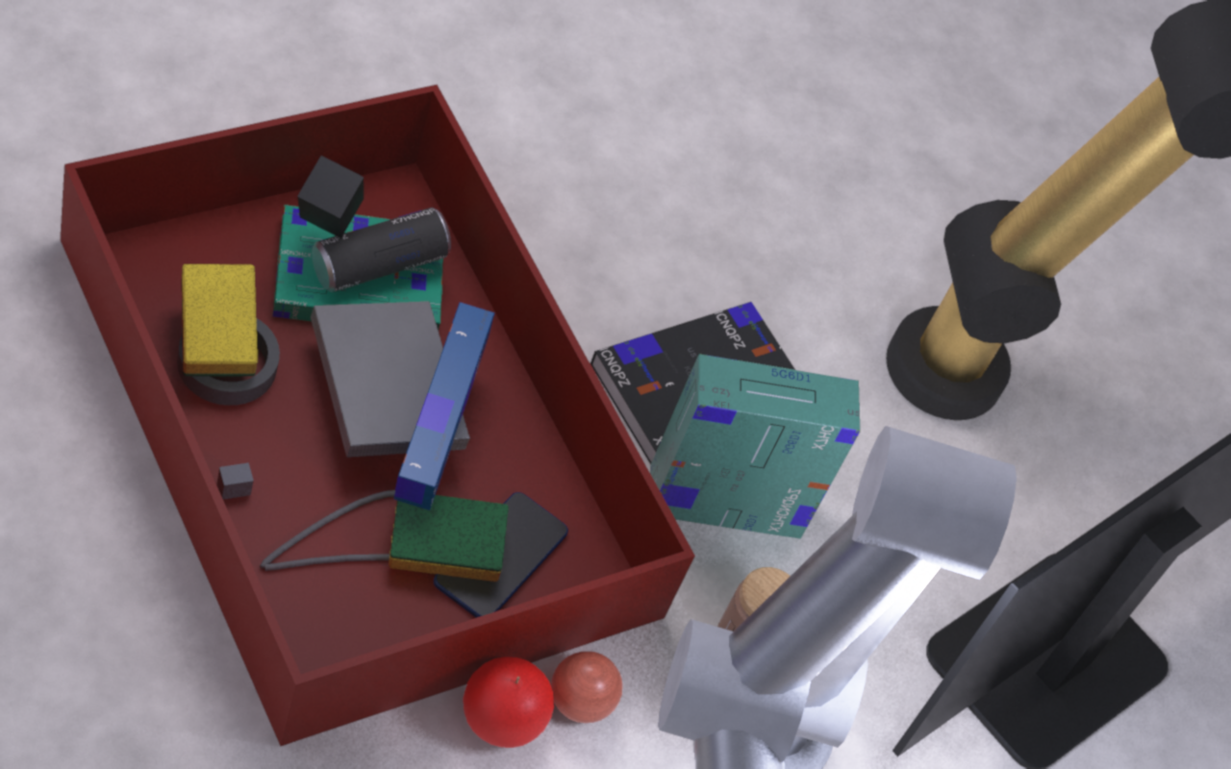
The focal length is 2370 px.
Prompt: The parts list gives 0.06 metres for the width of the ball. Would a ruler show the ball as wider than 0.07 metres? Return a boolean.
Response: False

